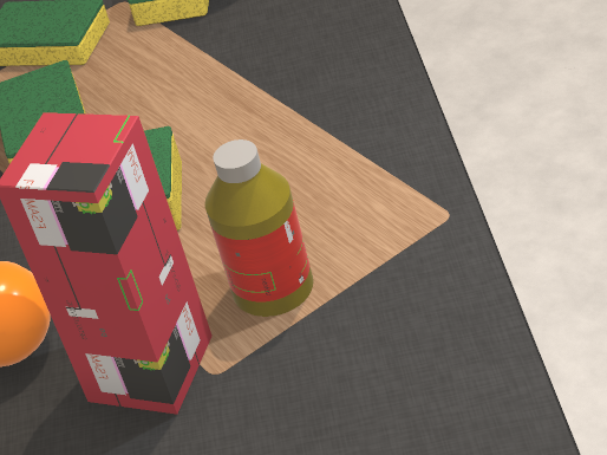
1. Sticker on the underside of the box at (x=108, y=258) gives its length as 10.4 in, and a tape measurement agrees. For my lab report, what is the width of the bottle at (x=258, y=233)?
Measured across, the bottle at (x=258, y=233) comes to 2.8 in.
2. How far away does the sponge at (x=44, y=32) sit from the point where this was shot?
The z-distance from the camera to the sponge at (x=44, y=32) is 62.1 in.
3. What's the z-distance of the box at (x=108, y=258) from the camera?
The box at (x=108, y=258) has a depth from the camera of 40 in.
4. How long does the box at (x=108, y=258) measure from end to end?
The overall length of the box at (x=108, y=258) works out to 10.4 in.
